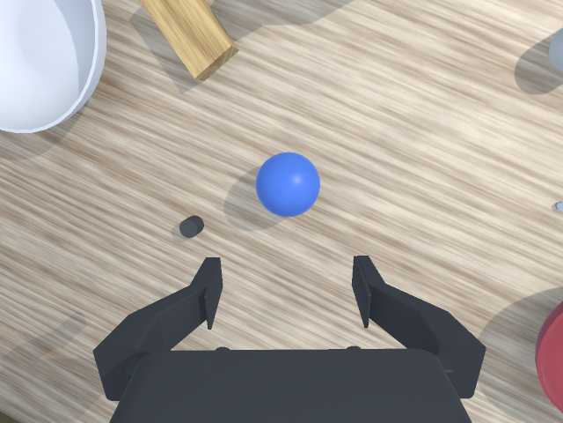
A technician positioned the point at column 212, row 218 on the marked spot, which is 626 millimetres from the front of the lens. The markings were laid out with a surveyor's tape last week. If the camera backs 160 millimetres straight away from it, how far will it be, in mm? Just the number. 786
